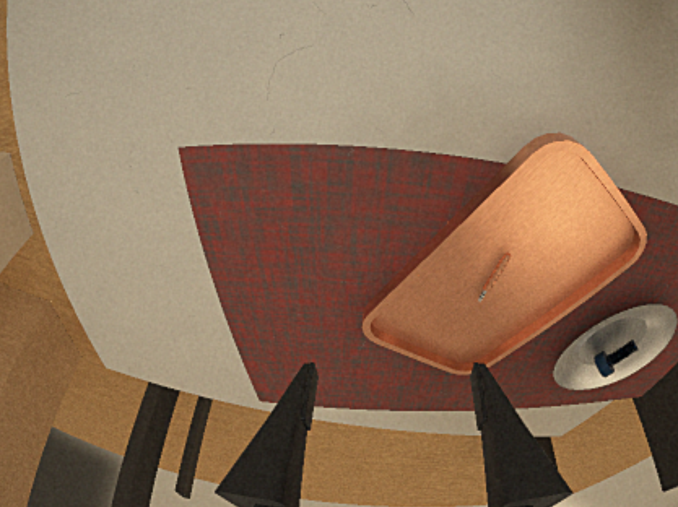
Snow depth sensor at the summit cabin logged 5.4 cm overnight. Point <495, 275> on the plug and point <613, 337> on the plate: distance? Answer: 20.2 cm
